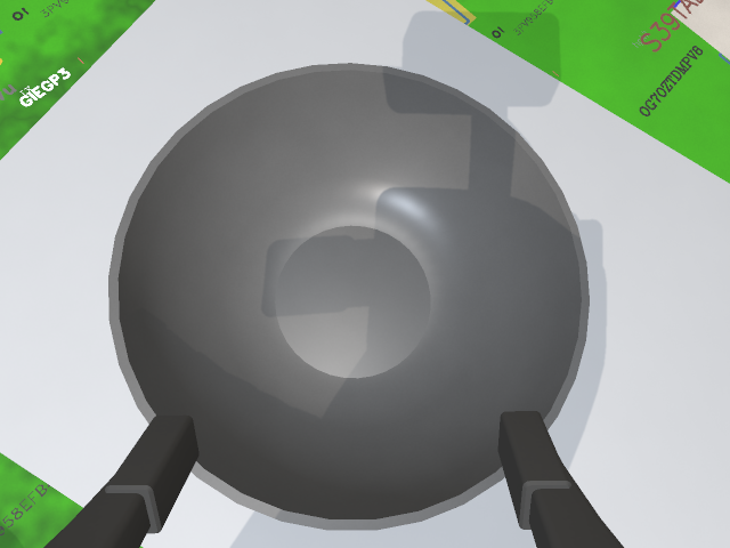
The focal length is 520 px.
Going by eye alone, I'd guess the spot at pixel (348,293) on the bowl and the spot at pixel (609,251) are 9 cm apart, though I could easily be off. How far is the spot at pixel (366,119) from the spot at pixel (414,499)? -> 14 cm
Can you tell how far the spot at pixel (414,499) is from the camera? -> 16 cm
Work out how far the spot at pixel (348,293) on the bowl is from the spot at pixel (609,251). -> 12 cm
